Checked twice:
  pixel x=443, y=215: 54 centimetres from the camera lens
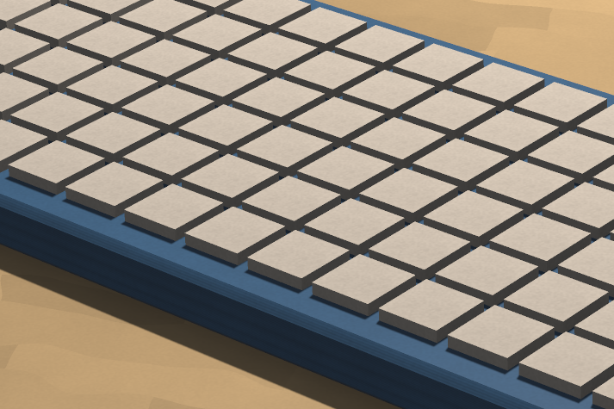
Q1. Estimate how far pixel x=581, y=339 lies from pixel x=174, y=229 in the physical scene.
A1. approx. 7.8 centimetres

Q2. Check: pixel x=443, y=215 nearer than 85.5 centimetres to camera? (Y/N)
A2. Y

